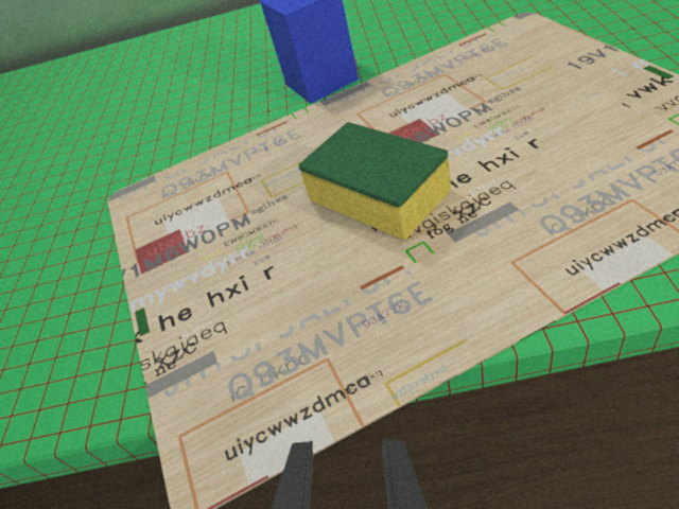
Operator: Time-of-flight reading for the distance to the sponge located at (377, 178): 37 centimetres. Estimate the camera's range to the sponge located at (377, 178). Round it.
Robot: 37 centimetres
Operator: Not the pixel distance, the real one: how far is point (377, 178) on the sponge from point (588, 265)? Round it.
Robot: approx. 15 centimetres
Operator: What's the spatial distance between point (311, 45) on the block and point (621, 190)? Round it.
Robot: approx. 30 centimetres
